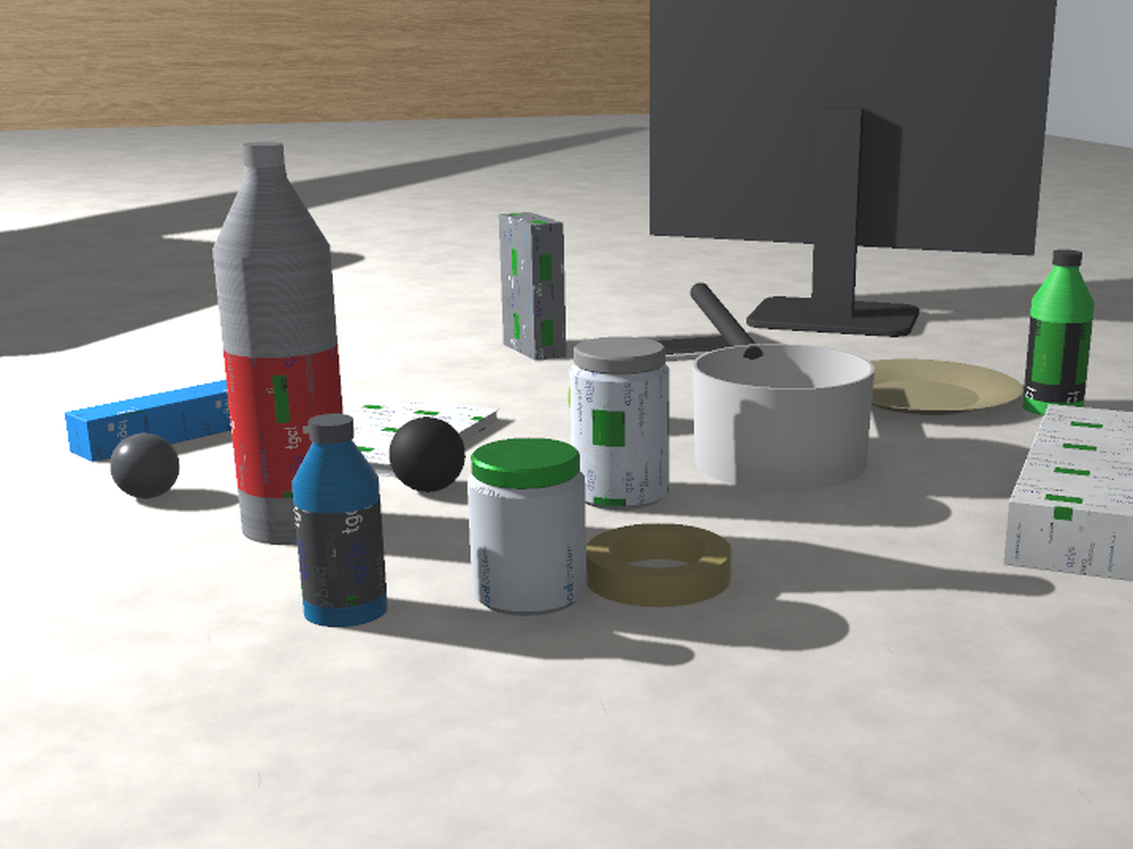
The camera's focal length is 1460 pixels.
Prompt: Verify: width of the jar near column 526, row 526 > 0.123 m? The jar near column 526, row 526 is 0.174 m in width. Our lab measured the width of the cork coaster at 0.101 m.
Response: yes

